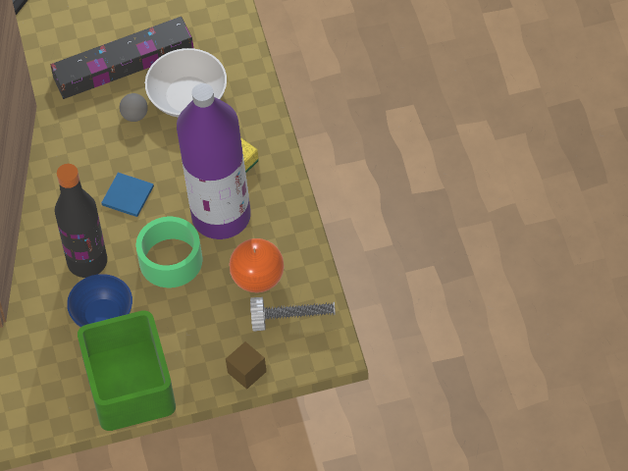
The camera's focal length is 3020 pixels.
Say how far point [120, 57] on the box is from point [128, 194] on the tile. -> The straight-line distance between point [120, 57] on the box and point [128, 194] on the tile is 0.23 metres.
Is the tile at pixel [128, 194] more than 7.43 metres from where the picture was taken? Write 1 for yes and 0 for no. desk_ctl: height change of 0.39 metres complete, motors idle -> 0
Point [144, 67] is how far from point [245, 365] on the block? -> Going straight from point [245, 365] on the block to point [144, 67] covers 0.58 metres.
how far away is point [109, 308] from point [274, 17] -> The vector from point [274, 17] to point [109, 308] has a length of 1.22 metres.
